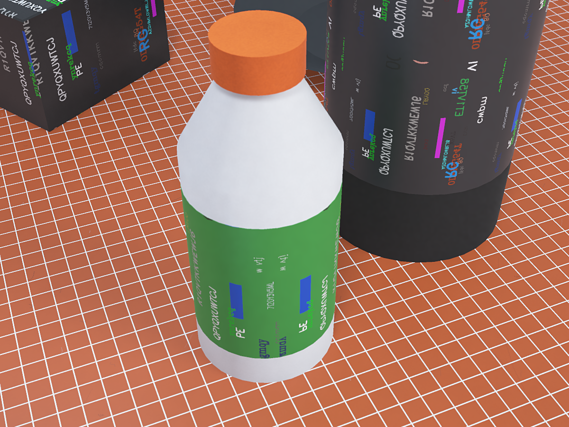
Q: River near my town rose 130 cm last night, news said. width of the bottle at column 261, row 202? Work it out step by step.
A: Depth ≈ 26.2 cm
Endpoints: (181, 196), (341, 196)
Size in pixels = 341 − 181 = 160 px
Focal length ≈ 770 px
Actual size = depth × size in pixels ÷ focal length = 26.2 × 160 ÷ 770 = 5.4 cm
